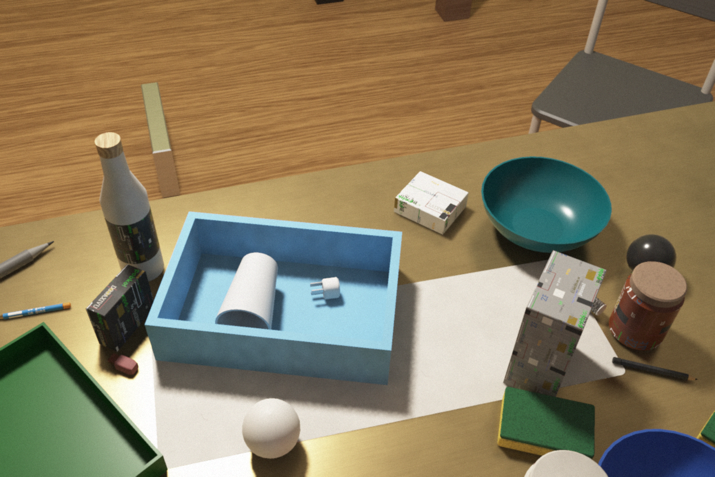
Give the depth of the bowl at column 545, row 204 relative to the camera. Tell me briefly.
Maybe 115 cm.
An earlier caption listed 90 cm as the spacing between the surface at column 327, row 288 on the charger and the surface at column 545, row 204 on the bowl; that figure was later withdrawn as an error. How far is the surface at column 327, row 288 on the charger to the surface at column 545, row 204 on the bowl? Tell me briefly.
About 40 cm apart.
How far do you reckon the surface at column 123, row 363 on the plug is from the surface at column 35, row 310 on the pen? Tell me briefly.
Roughly 16 cm.
